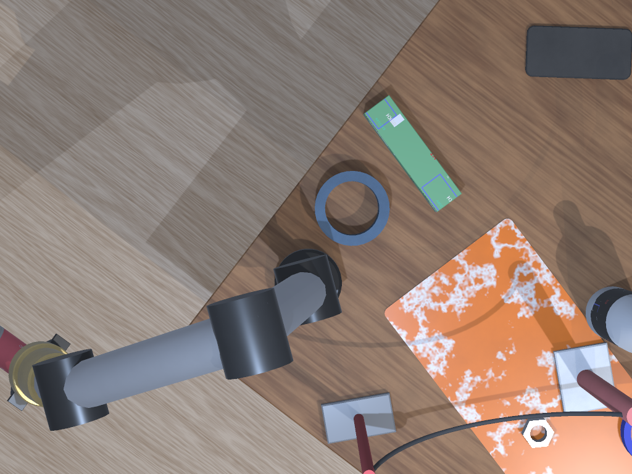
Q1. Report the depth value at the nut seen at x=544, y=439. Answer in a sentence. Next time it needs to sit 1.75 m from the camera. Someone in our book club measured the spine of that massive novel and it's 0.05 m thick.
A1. The z-distance from the camera to the nut seen at x=544, y=439 is 2.13 m.

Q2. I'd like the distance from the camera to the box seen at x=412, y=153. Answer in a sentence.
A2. In camera coordinates, the box seen at x=412, y=153 has a depth of 2.1 m.

